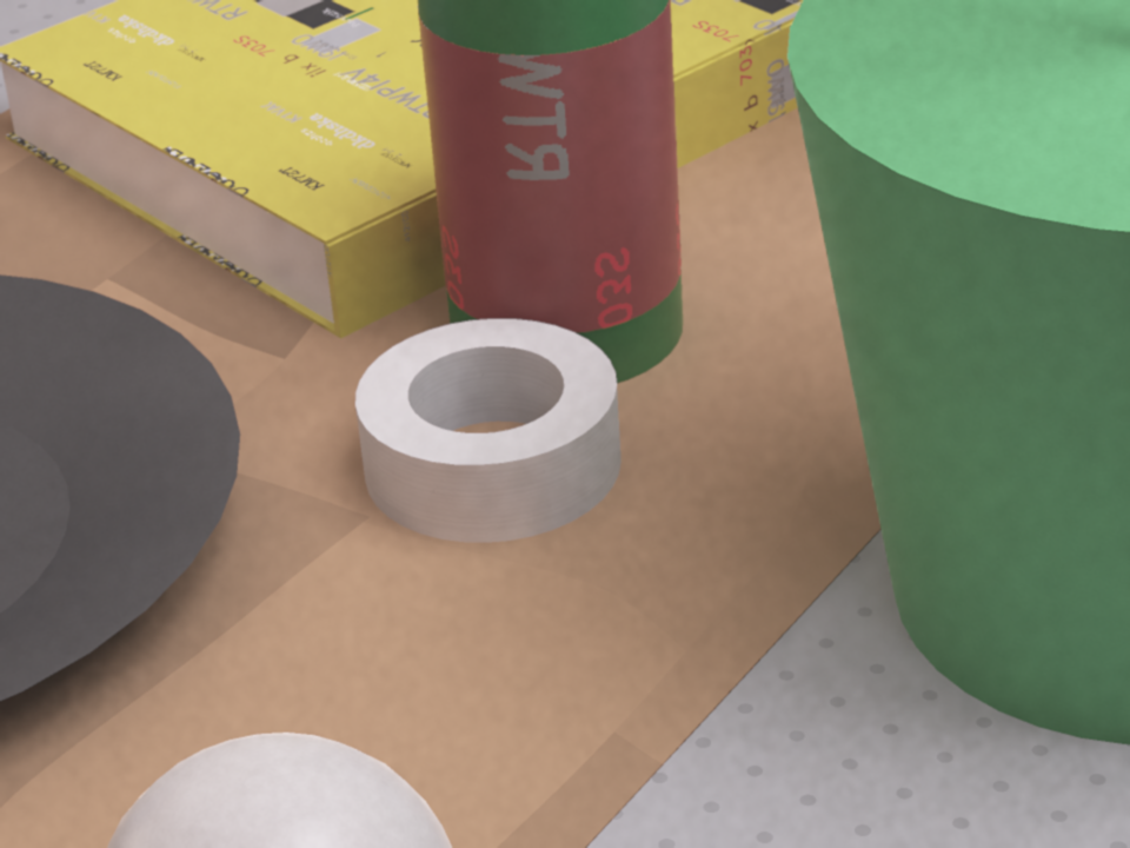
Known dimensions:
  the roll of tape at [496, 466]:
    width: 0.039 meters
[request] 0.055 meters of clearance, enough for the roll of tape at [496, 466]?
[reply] Yep
